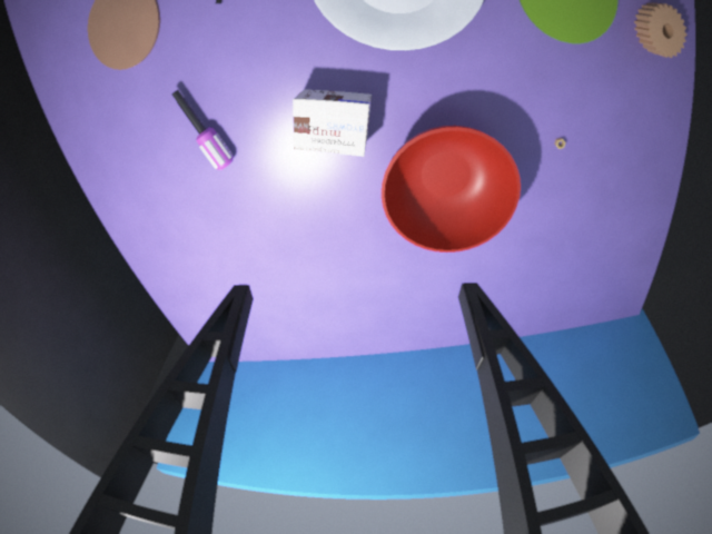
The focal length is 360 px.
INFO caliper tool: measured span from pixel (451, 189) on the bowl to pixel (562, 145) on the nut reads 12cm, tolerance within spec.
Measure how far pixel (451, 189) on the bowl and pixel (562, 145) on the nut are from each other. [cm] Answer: It comes to 12cm.
